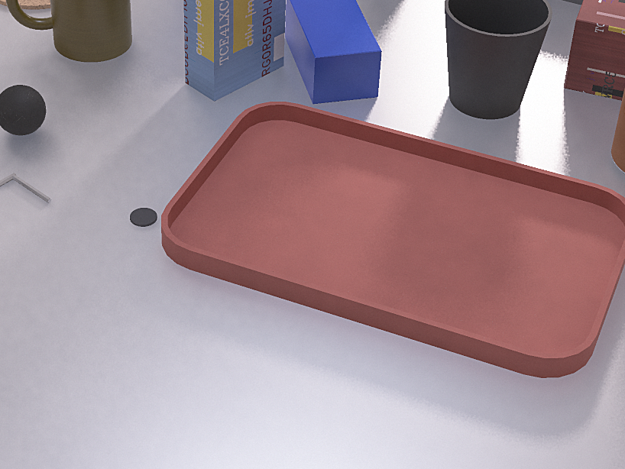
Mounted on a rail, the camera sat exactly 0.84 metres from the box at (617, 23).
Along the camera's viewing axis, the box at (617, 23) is 0.84 metres out.
